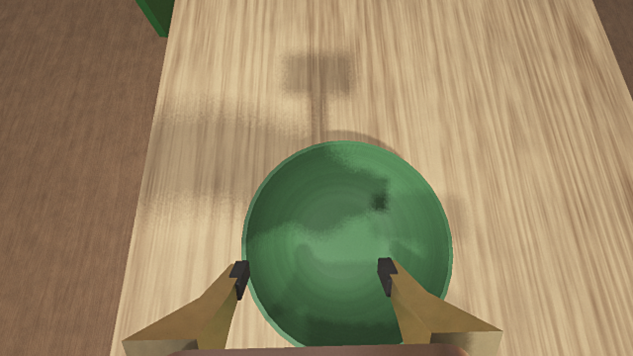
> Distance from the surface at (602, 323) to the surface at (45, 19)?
2199 mm
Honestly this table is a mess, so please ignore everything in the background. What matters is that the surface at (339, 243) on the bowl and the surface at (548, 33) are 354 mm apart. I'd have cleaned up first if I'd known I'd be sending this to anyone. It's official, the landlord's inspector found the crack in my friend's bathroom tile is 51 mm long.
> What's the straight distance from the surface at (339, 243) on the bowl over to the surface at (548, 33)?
354 mm
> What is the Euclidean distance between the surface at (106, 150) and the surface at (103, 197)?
219 mm
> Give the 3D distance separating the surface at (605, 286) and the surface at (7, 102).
1997 mm
